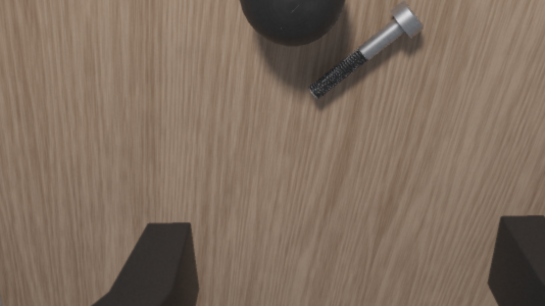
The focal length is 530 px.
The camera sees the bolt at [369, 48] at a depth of 22.9 cm.
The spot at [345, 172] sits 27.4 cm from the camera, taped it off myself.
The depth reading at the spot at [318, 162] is 27.2 cm.
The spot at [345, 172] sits 27.4 cm from the camera.
